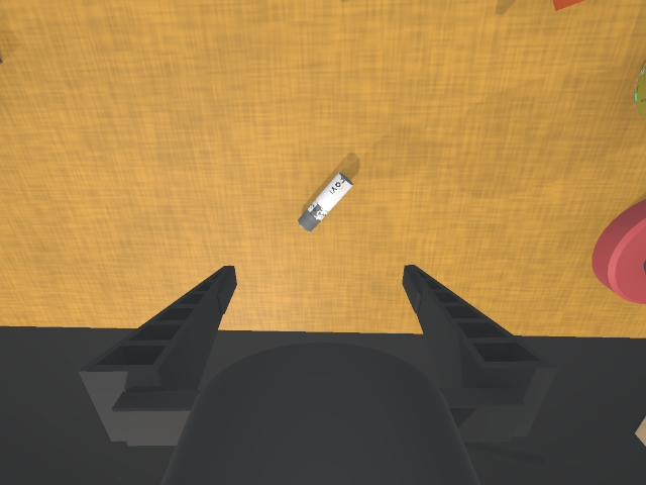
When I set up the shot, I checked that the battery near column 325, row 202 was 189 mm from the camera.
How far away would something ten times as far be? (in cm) 189 cm
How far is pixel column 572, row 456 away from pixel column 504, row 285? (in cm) 158.4 cm
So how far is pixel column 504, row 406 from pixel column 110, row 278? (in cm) 26.2 cm
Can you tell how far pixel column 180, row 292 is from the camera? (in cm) 23.8 cm
